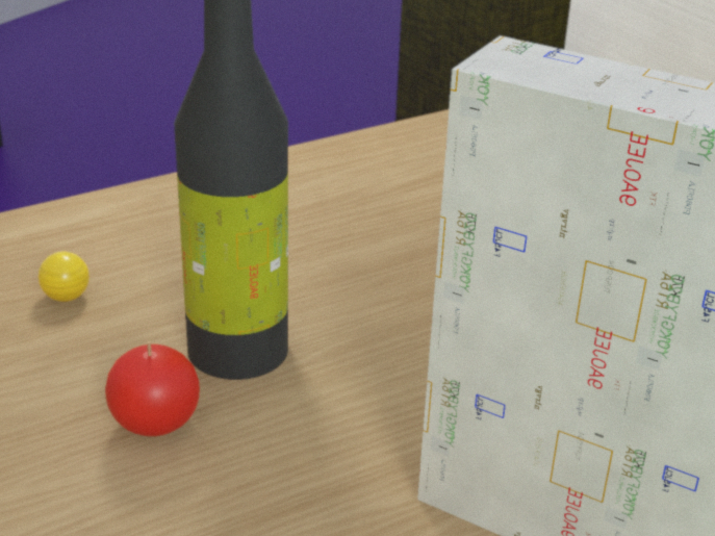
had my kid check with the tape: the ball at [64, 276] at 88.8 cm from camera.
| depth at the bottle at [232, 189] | 75.2 cm |
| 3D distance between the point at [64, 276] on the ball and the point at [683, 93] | 51.2 cm |
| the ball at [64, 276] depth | 88.8 cm |
